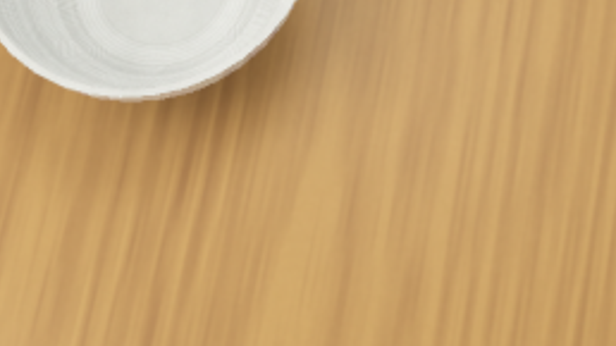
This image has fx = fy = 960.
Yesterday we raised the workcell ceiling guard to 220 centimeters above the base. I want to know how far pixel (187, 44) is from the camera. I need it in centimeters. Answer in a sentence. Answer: That's 44.3 cm.
